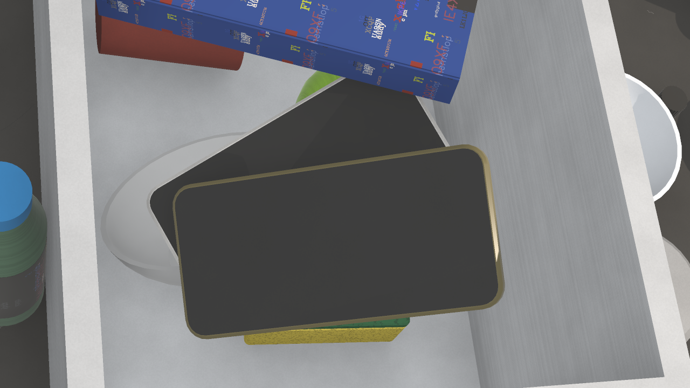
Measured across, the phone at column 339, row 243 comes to 7.6 cm.
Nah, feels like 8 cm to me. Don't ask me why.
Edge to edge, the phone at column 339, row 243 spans 7.6 cm.
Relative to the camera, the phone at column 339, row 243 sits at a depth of 60.2 cm.
